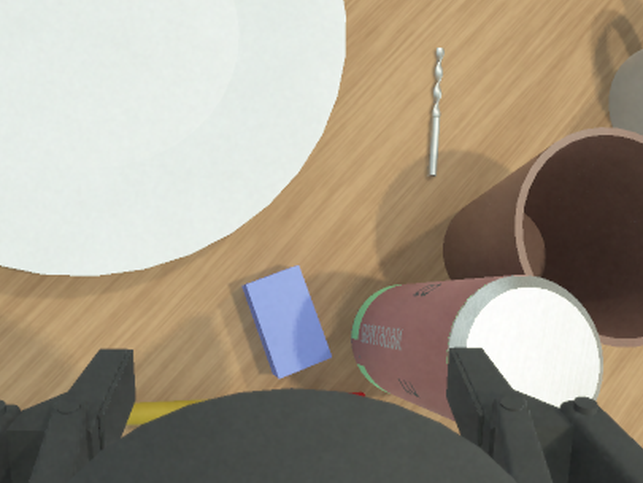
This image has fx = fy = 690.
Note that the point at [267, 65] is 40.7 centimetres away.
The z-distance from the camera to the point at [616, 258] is 38 centimetres.
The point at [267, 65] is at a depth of 40.7 centimetres.
